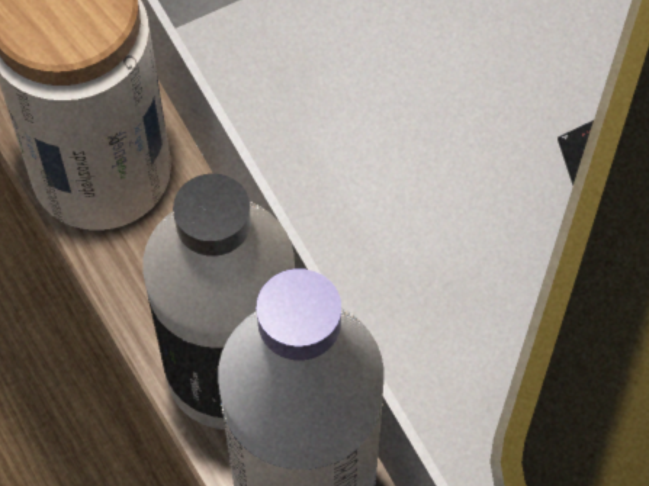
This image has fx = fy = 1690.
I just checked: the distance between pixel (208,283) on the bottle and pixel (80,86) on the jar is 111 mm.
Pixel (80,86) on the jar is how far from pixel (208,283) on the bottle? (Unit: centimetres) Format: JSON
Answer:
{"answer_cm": 11.1}
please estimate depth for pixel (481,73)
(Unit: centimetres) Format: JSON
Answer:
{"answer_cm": 87.2}
